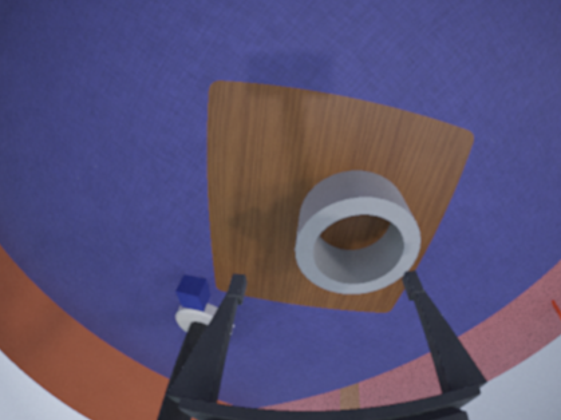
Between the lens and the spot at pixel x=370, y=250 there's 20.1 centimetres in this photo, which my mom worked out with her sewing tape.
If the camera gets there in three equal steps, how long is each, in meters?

0.067m

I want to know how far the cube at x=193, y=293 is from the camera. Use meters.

0.237m

